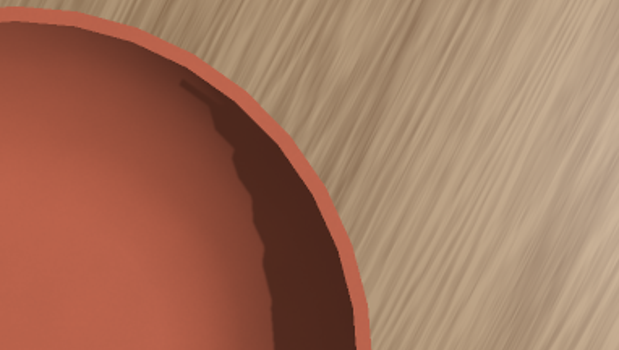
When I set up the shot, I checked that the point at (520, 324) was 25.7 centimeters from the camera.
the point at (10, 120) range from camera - 23.4 centimeters
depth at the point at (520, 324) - 25.7 centimeters
